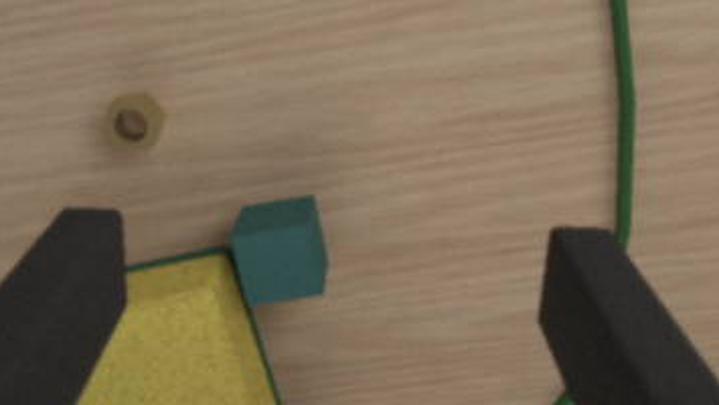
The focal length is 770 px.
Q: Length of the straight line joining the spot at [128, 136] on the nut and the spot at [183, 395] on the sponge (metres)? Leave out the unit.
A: 0.08
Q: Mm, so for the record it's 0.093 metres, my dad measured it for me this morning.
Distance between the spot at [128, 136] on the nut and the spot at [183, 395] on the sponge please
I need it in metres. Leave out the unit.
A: 0.093
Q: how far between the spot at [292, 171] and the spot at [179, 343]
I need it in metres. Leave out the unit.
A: 0.071
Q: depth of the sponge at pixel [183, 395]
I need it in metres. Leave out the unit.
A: 0.276
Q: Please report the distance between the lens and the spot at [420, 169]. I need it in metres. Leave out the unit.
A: 0.28
